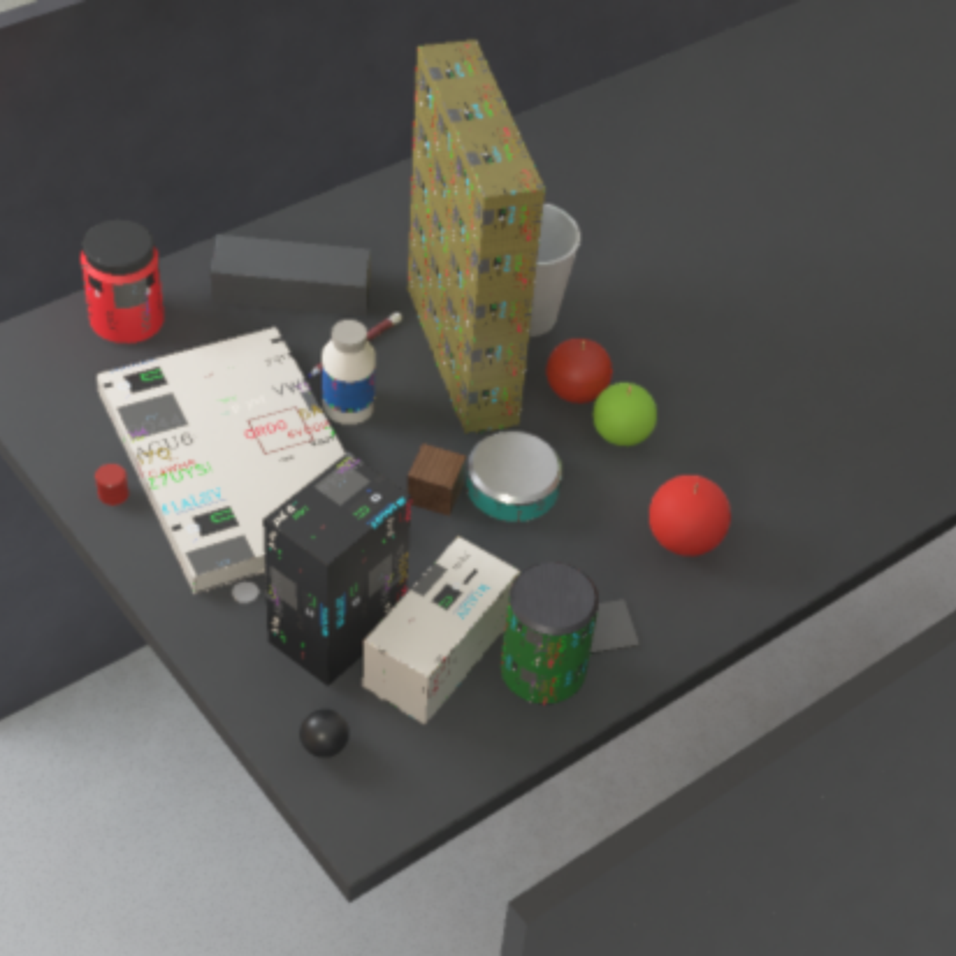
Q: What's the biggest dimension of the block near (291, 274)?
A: 0.15 m
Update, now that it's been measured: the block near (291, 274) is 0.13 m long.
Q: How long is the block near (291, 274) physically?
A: 0.13 m
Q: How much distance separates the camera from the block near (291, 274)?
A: 1.64 m
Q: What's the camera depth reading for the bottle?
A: 1.55 m
